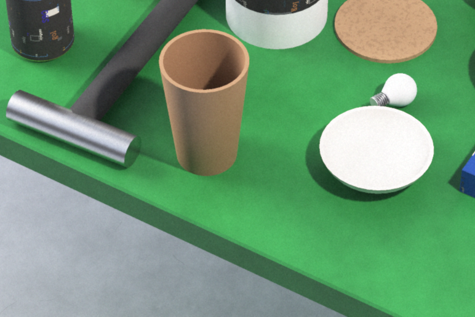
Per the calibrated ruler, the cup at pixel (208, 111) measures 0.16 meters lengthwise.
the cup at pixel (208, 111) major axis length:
0.16 meters
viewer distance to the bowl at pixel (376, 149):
2.02 meters
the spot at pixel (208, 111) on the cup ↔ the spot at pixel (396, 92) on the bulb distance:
0.25 meters
